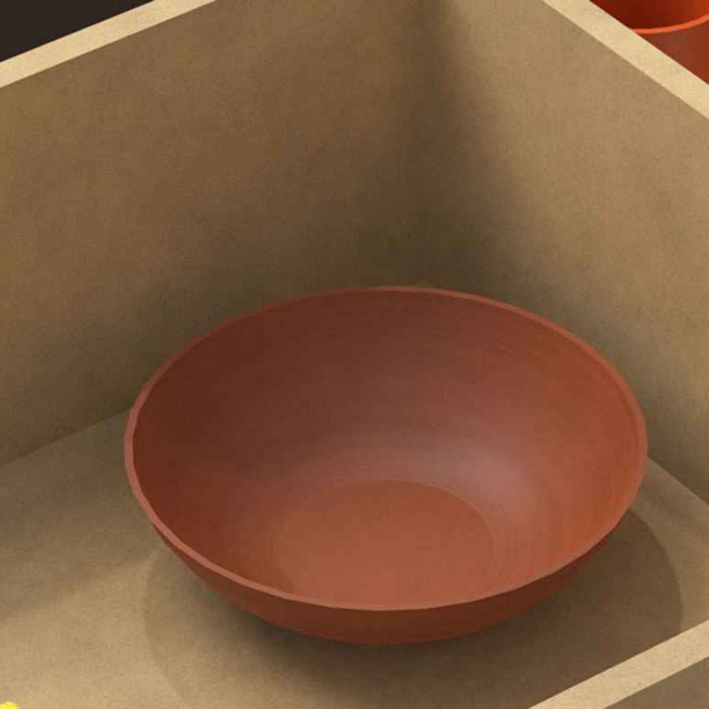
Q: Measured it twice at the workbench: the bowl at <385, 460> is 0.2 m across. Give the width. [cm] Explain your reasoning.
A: Real size ≈ 20.0 cm (your figure)
Answer: 20.0 cm
